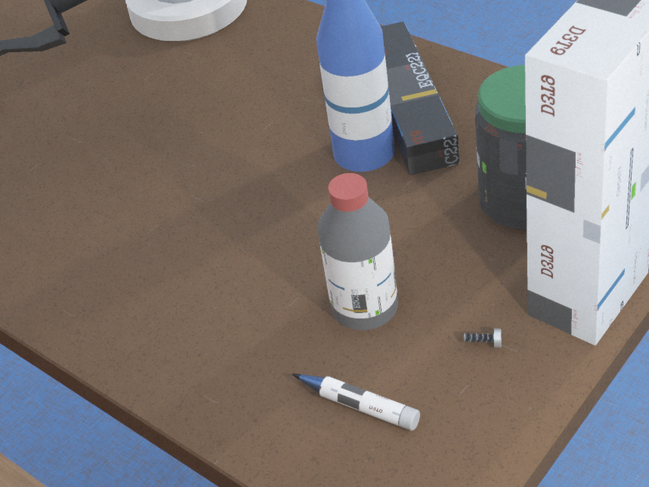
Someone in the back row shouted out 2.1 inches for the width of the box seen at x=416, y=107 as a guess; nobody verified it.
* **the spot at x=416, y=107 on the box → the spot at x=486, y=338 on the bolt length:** 10.7 inches
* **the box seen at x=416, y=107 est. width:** 1.9 inches
